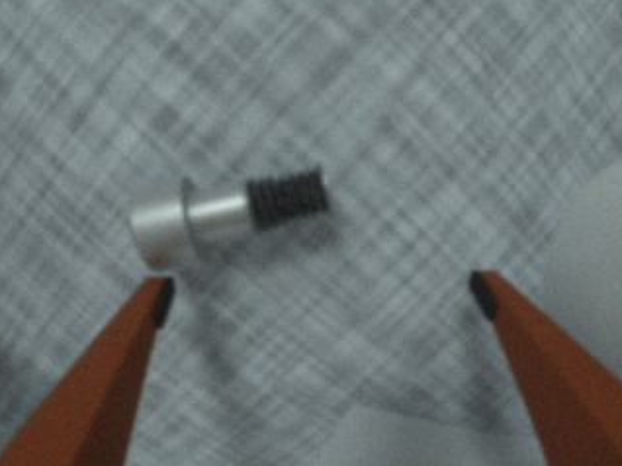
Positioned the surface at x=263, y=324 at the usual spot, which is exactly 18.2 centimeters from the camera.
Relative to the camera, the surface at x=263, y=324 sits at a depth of 18.2 centimeters.
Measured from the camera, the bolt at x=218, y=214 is 14.1 centimeters away.
